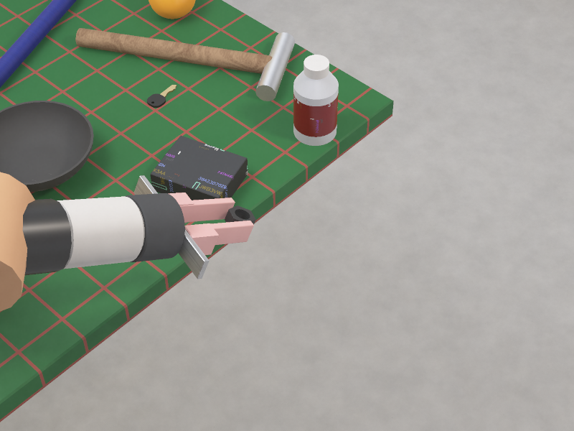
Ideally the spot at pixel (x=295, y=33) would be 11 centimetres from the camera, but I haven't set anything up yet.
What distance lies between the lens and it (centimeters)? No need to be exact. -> 294 centimetres
